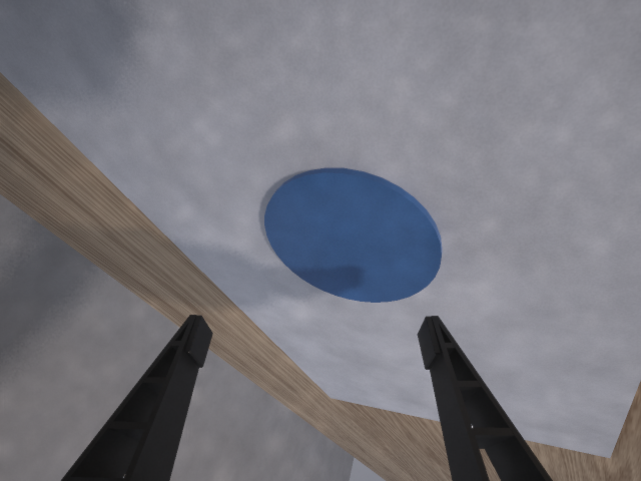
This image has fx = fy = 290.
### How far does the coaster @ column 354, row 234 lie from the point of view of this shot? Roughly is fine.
Close to 0.14 metres.

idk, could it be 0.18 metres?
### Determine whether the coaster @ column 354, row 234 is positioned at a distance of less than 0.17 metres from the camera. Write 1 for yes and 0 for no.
1

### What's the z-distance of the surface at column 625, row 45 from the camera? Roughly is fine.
Looks like 0.07 metres.

